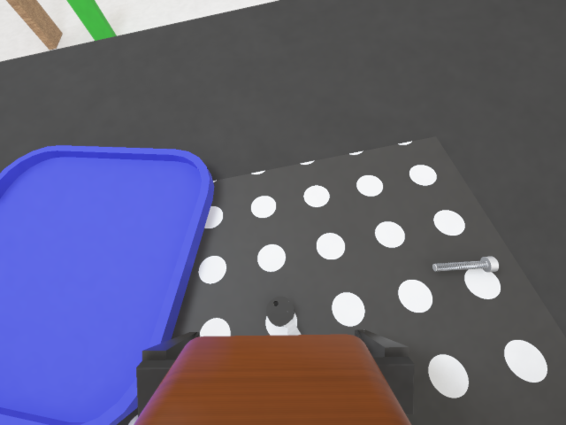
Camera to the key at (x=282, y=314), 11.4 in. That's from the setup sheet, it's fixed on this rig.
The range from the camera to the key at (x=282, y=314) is 11.4 in.
